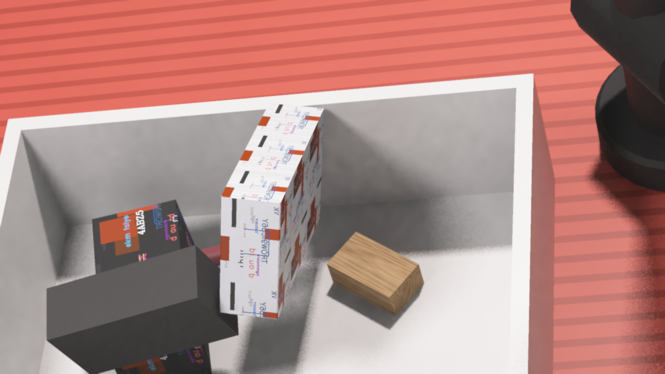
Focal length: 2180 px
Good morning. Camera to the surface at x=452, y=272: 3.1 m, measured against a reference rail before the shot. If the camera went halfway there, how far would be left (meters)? 1.55 m.
